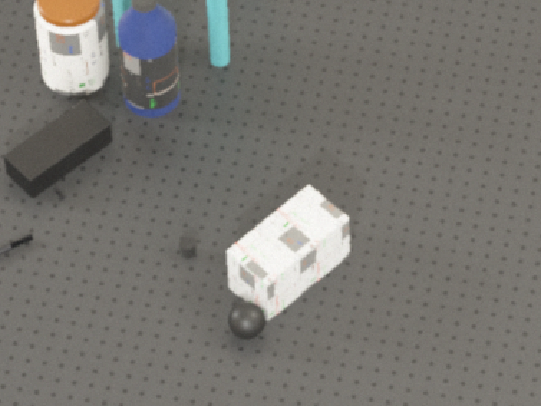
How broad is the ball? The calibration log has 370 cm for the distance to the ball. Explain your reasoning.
Distance ≈ 370.0 cm (your figure)
Edges: (228, 320), (264, 320)
Size in the image = 264 − 228 = 36 px
Focal length ≈ 3260 px
Physical size = distance × size in the image / focal length = 370.0 × 36 / 3260 = 4.1 cm
